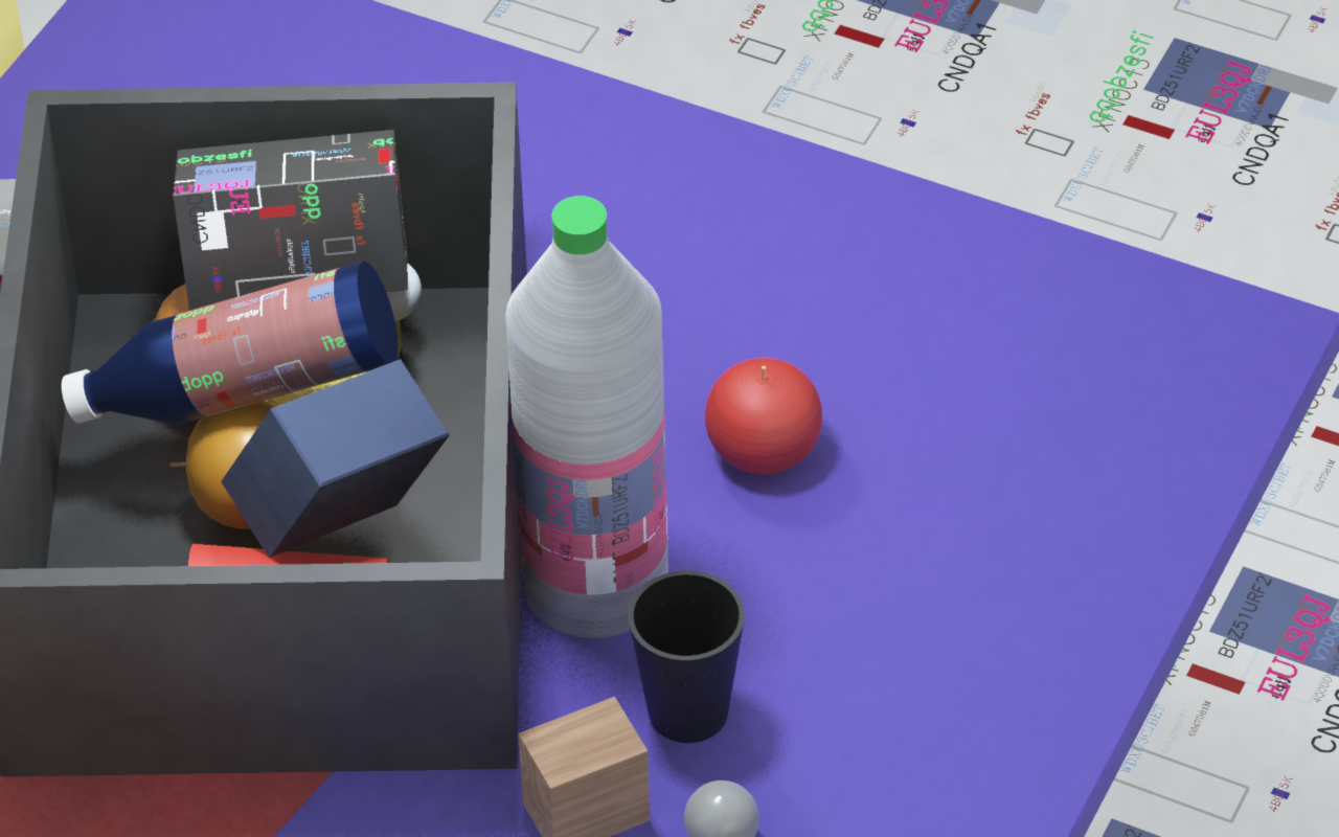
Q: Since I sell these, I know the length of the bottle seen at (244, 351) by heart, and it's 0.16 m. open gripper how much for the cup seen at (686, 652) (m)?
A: 0.05
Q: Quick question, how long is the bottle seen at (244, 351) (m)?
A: 0.16
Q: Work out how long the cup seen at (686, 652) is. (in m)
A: 0.08
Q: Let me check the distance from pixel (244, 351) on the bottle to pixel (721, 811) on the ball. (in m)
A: 0.31
